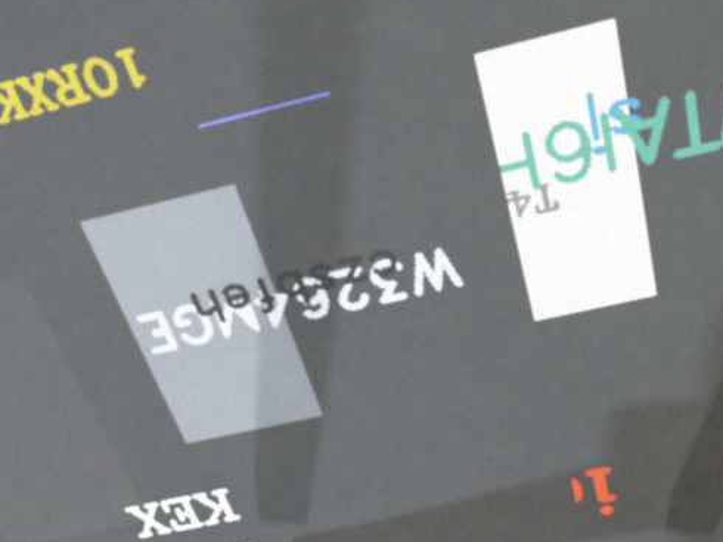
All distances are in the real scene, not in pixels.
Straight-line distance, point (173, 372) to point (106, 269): 18 millimeters.
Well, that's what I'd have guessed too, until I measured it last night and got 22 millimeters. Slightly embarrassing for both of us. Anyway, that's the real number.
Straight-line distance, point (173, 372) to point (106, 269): 22 millimeters.
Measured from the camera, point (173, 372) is 148 millimeters away.
